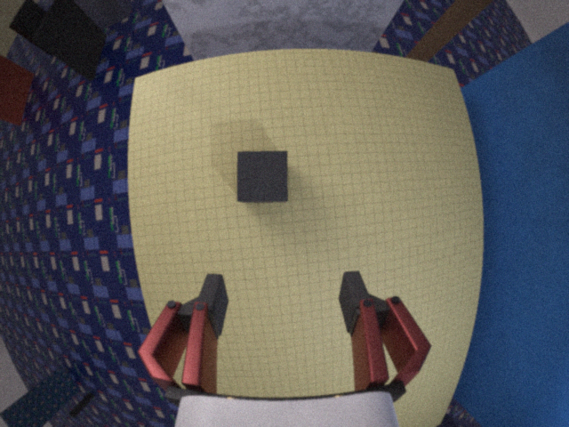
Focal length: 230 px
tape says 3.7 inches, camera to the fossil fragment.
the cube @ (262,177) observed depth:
9.8 inches
